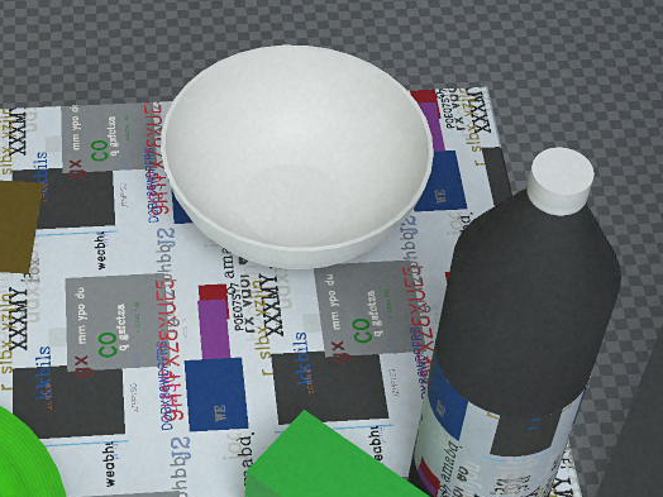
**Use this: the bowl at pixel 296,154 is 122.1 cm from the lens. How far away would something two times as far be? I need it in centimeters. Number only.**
244.2

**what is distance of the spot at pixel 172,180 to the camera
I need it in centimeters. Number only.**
111.6

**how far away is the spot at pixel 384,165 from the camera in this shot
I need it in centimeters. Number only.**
119.8

